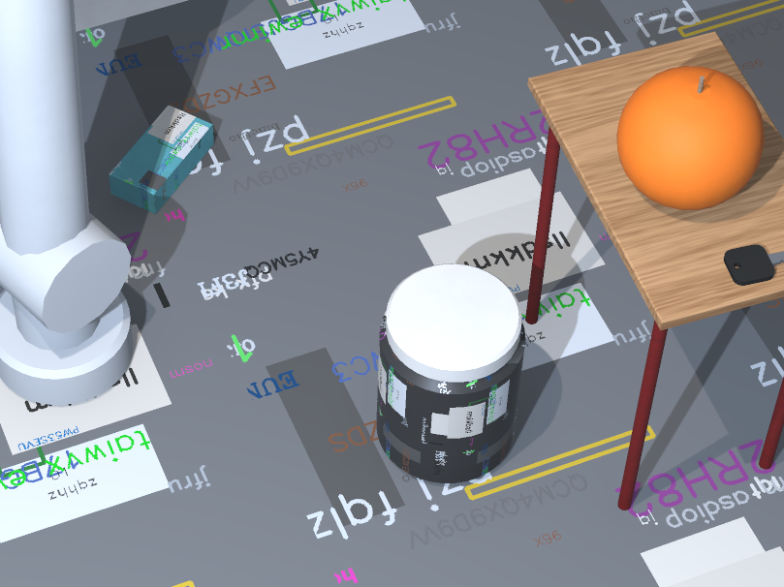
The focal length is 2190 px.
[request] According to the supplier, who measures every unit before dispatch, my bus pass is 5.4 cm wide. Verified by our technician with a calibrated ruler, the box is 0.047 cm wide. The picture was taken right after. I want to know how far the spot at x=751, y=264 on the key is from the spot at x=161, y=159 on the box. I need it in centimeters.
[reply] 45.2 cm.
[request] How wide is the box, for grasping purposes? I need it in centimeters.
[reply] That 0.047 cm doesn't fit this picture. I'd estimate 4 cm.
